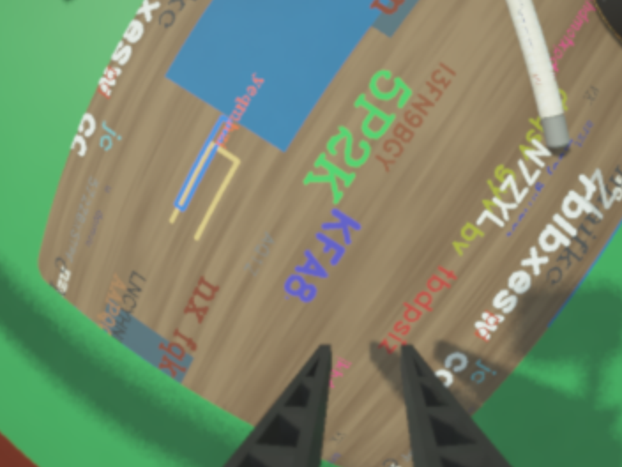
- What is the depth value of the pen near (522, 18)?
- ~4.7 inches
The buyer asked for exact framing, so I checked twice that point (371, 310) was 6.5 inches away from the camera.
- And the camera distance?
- 6.5 inches
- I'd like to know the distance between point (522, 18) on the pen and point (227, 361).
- ~7.9 inches
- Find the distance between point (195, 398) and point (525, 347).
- ~6.8 inches
